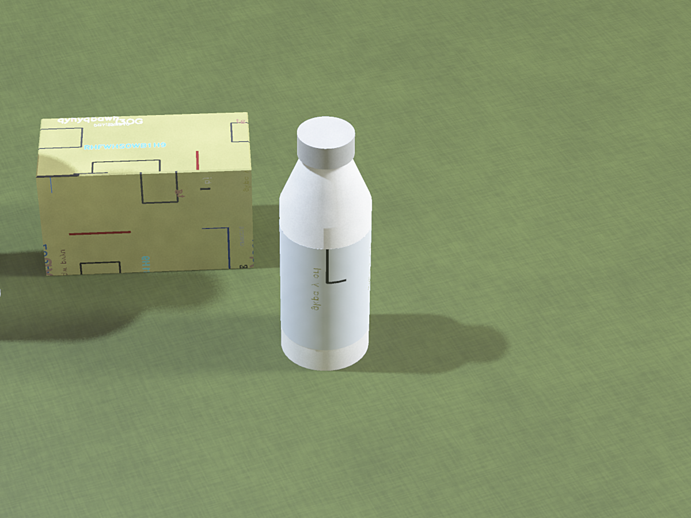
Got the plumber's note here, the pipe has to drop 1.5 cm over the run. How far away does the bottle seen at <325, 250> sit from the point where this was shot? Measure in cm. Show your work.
True size ≈ 4.8 cm
Endpoints: (280, 243), (370, 243)
Size in pixels = 370 − 280 = 90 px
Focal length ≈ 1880 px
Depth = focal length × true size ÷ size in pixels = 1880 × 4.8 ÷ 90 = 100.3 cm
